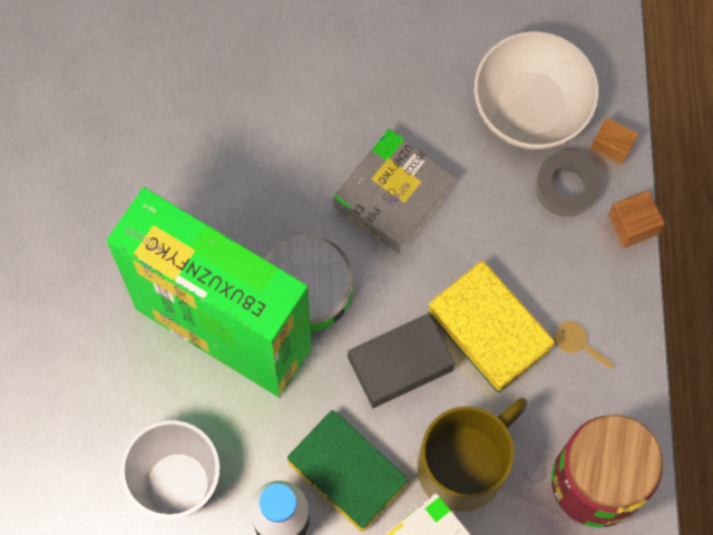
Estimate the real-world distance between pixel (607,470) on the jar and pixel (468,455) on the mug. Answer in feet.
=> Approximately 0.5 feet.
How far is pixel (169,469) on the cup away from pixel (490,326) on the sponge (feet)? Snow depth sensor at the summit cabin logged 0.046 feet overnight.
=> Approximately 1 foot.
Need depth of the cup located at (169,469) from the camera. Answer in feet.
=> Approximately 5 feet.
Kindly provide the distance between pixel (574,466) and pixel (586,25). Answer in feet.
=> Approximately 1.5 feet.
